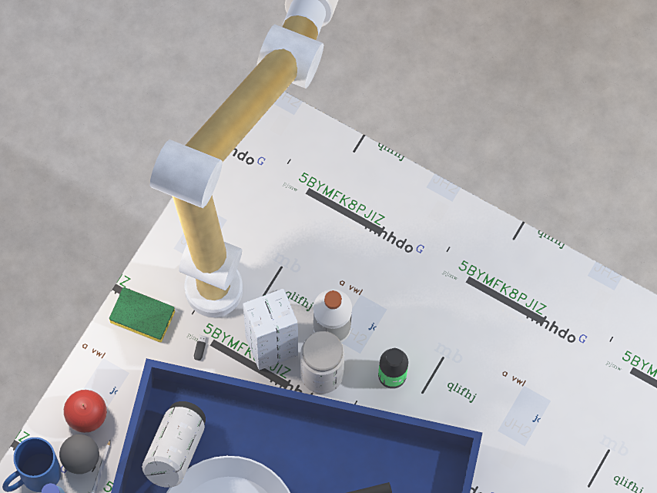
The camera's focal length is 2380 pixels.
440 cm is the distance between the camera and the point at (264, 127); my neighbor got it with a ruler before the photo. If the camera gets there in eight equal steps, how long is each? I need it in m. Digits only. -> 0.55
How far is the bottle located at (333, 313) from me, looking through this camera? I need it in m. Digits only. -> 4.14
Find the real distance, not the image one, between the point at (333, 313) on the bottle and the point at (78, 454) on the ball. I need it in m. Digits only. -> 0.5
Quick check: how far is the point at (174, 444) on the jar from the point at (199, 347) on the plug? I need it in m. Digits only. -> 0.24
